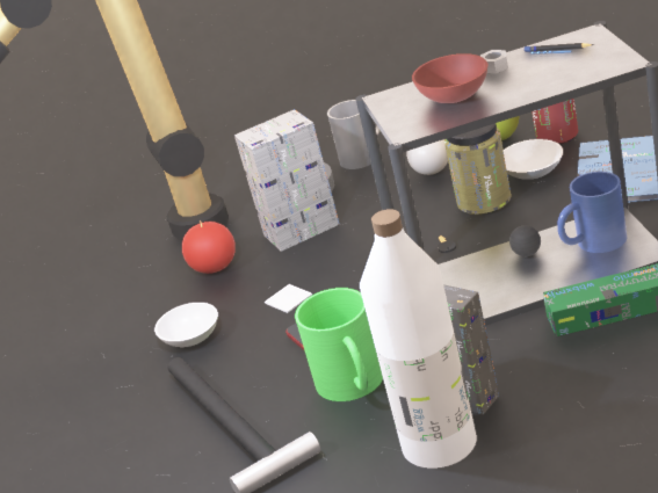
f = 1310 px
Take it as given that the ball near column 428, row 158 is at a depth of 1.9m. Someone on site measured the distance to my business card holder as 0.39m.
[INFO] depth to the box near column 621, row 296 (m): 1.52
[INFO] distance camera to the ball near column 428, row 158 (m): 1.9
